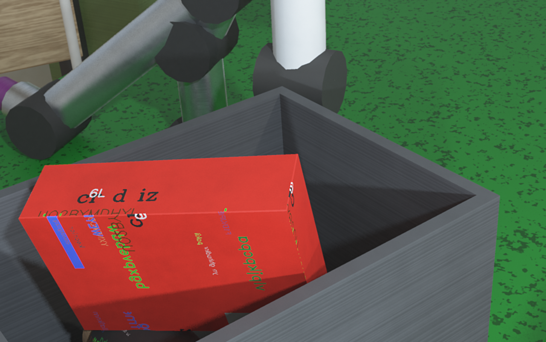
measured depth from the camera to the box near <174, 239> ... 62.7 cm
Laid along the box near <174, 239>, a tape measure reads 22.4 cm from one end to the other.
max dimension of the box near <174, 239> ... 22.4 cm
